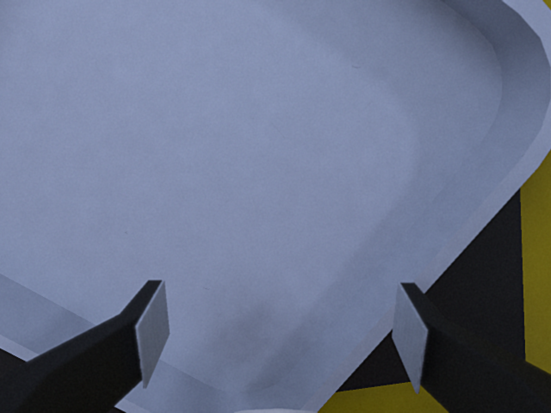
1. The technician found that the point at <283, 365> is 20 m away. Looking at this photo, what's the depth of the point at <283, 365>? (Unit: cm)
I think there's been a mix-up: it looks like 19.8 cm, not 20 m.
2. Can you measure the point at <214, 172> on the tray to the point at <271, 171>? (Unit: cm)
2.4 cm
